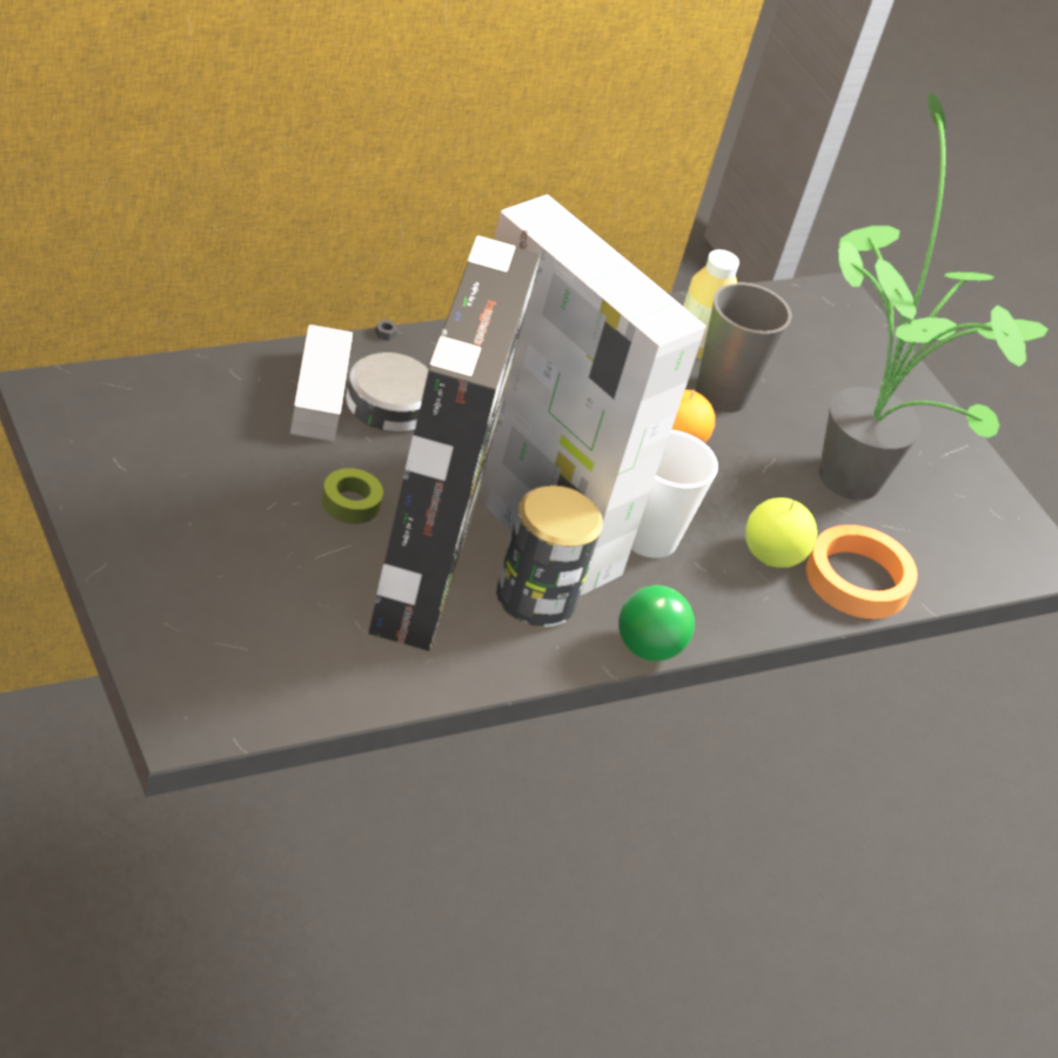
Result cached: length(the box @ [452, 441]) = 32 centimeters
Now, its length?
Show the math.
Real span ≈ 32.0 cm, as given
So the length is 32.0 cm.
